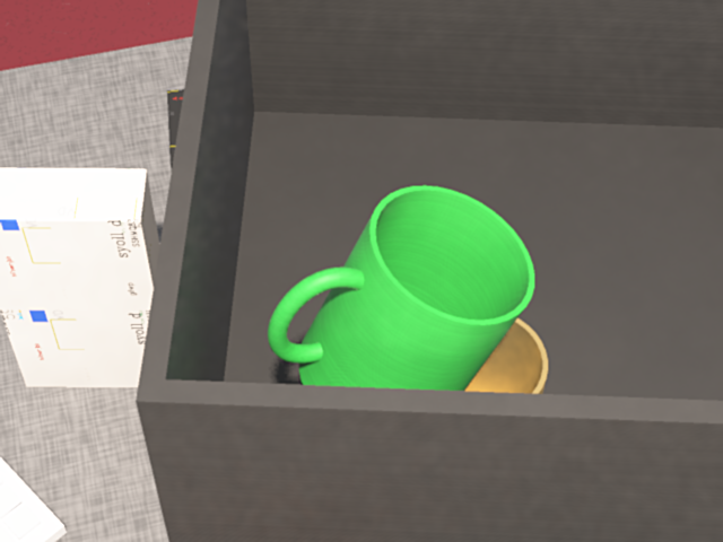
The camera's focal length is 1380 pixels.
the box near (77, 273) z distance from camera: 0.81 m.
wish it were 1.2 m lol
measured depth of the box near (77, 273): 0.81 m.
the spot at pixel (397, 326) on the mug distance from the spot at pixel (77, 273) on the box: 0.23 m.
